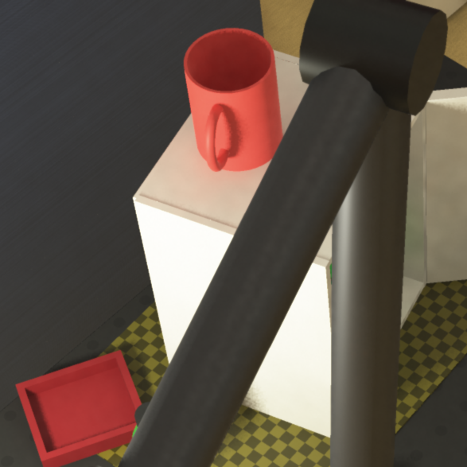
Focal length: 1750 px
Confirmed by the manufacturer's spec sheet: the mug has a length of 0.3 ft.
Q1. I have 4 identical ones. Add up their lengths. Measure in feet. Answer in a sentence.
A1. That would be 1.2 ft.

